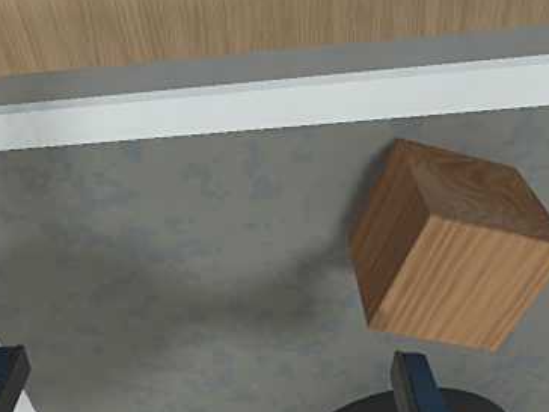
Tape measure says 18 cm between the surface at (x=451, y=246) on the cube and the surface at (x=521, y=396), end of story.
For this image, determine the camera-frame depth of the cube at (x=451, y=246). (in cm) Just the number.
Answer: 19
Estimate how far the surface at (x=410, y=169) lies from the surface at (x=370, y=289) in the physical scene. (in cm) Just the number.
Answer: 5
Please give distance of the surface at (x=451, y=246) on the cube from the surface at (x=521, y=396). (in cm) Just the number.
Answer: 18
